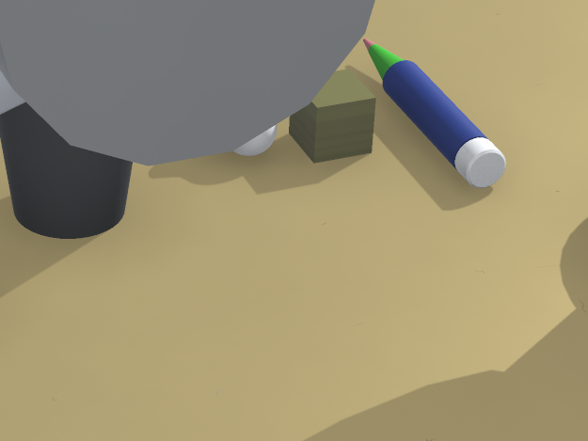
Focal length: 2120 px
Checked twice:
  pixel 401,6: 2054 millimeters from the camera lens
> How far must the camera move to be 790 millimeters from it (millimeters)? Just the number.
1264
